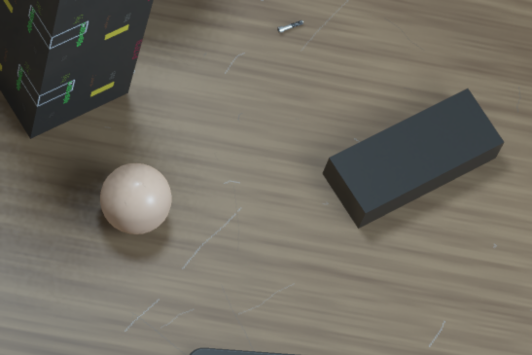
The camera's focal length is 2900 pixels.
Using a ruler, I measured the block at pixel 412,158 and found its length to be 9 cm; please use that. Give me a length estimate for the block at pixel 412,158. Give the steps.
Real size: about 9.0 cm, as given
So the length is 9.0 cm.
